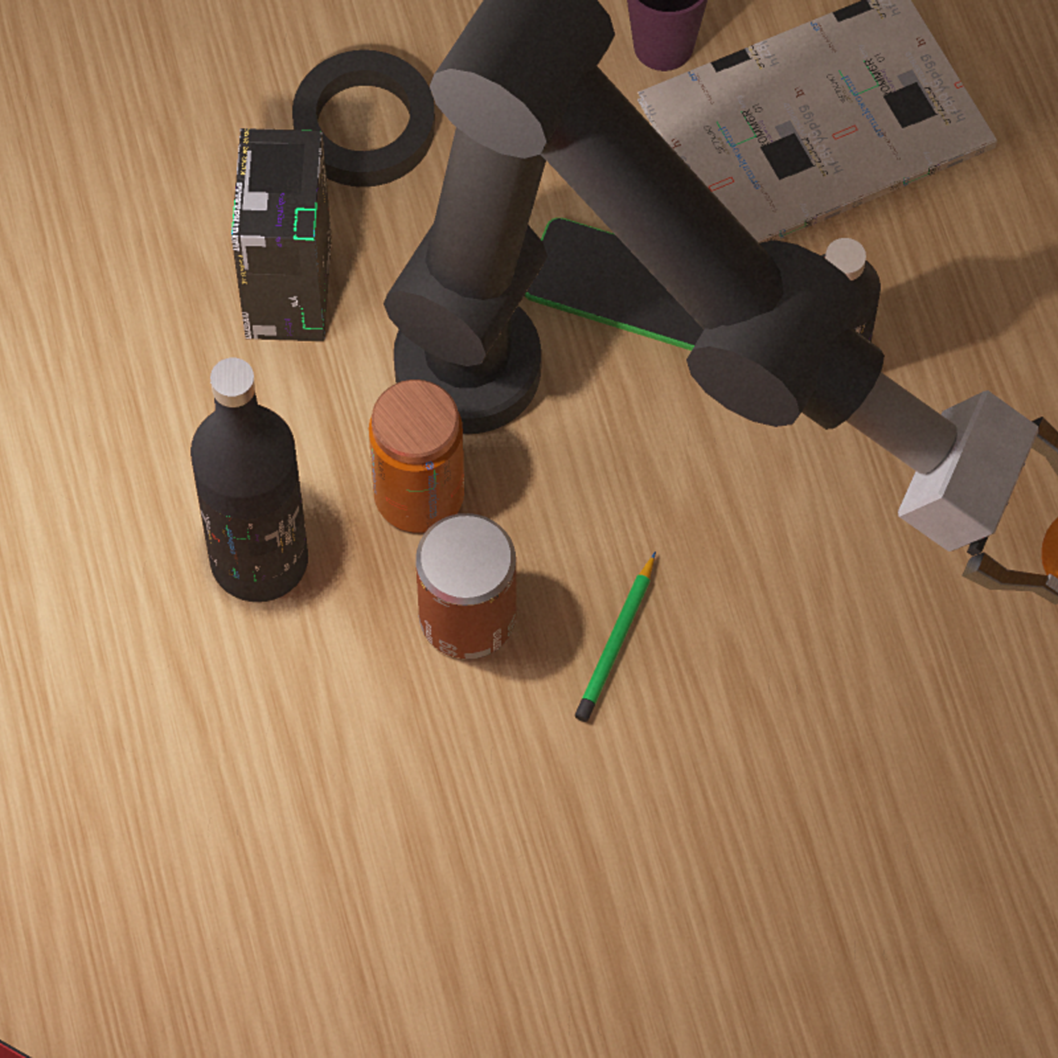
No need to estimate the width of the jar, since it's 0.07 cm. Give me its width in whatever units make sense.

That 0.07 cm doesn't fit this picture. I'd estimate 0.07 metres.

